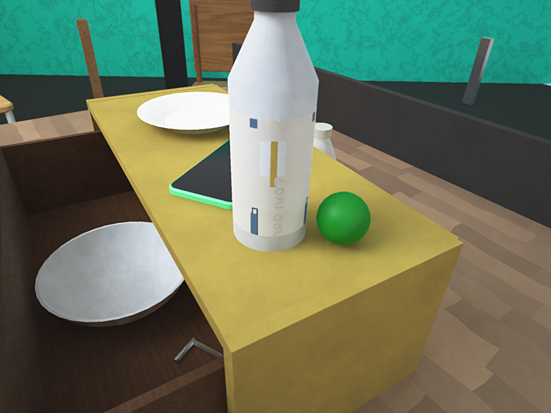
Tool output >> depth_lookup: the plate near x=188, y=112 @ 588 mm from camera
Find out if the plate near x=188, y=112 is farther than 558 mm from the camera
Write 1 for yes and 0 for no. 1
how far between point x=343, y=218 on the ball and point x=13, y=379 283 mm
